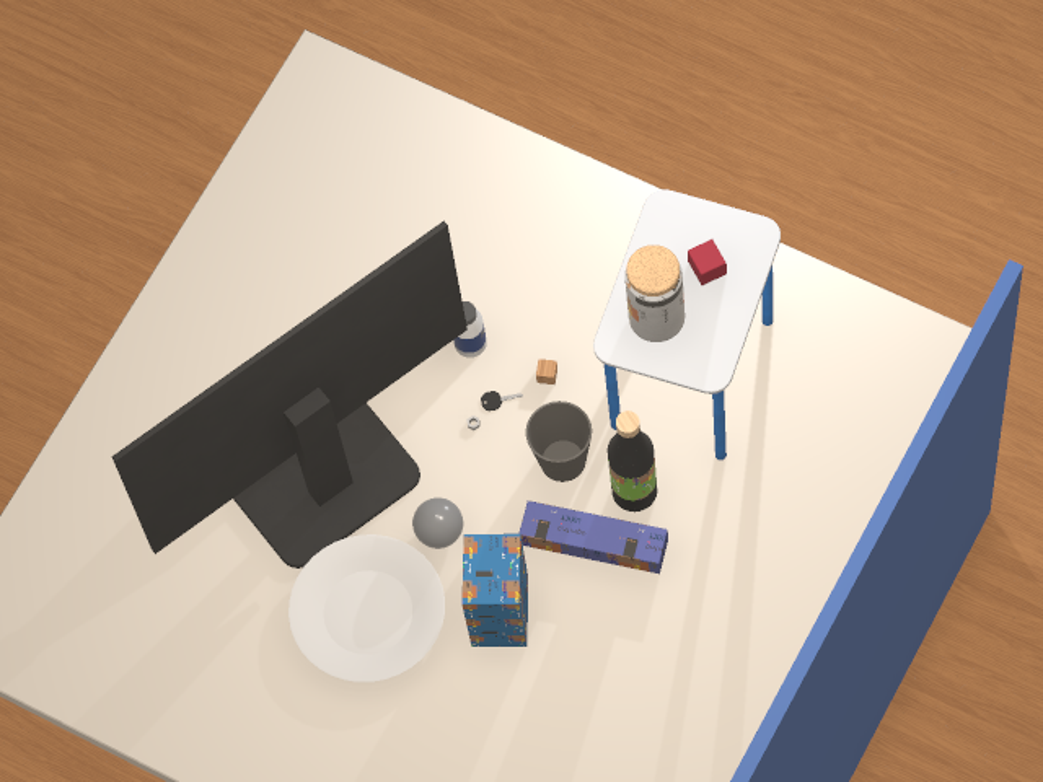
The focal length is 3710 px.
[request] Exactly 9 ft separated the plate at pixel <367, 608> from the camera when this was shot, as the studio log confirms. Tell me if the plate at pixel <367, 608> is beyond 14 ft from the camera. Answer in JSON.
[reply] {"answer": false}
